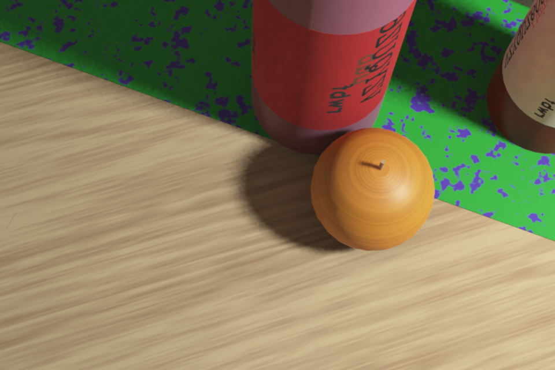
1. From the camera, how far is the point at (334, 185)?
50.7 centimetres
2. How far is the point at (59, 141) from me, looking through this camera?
57.7 centimetres
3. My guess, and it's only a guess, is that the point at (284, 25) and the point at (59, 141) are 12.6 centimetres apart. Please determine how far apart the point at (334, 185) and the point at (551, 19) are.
15 centimetres
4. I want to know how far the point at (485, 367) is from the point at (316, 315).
10.8 centimetres
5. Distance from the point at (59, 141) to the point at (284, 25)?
20.5 centimetres
